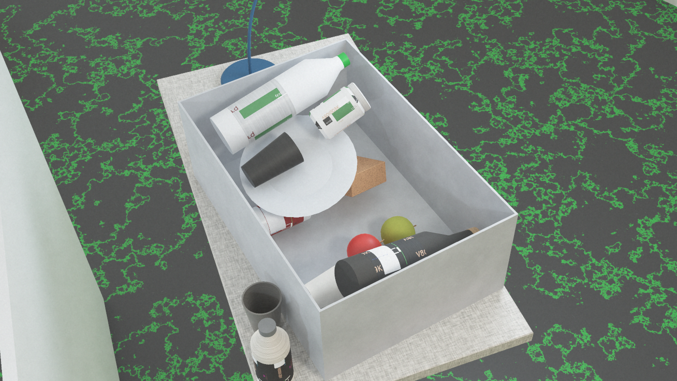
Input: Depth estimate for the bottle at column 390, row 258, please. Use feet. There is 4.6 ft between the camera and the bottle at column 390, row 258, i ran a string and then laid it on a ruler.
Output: 4.6 ft
